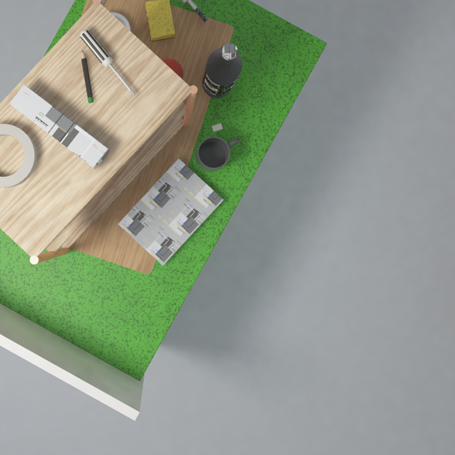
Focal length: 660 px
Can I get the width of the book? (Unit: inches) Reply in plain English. Edge to edge, the book spans 5.7 inches.
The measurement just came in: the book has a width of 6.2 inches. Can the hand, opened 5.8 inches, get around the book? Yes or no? no
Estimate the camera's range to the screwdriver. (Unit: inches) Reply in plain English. The screwdriver is at a depth of 50.5 inches.
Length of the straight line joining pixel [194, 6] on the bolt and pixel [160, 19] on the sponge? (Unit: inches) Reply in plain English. A straight line from pixel [194, 6] on the bolt to pixel [160, 19] on the sponge would be 3.9 inches long.
